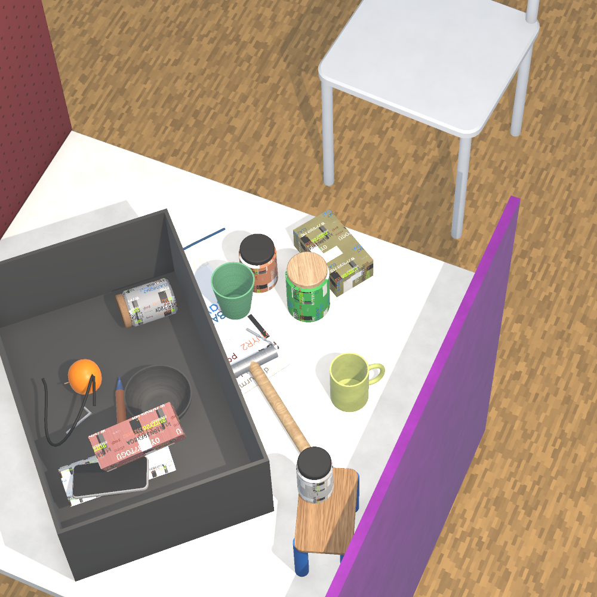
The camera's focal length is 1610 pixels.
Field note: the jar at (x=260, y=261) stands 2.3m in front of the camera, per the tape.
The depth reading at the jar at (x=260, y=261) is 2.3m.
